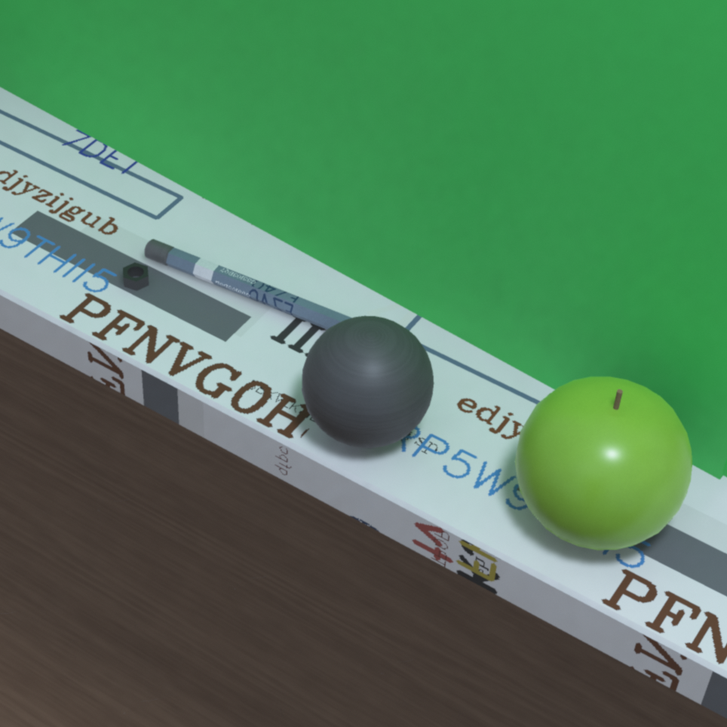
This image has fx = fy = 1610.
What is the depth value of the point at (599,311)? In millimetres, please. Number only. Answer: 745
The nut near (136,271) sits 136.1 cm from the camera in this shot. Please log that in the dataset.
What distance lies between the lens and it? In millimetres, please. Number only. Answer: 1361
